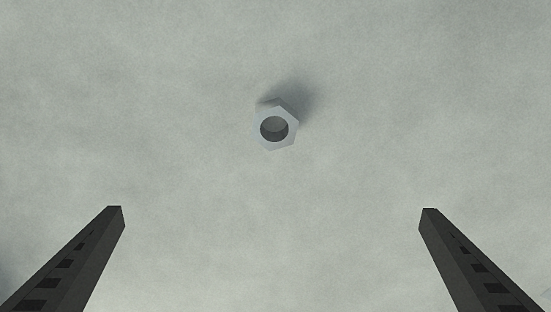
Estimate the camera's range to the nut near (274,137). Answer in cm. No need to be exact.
About 17 centimetres.
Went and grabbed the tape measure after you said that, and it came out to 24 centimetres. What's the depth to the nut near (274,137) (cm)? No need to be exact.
24 centimetres.
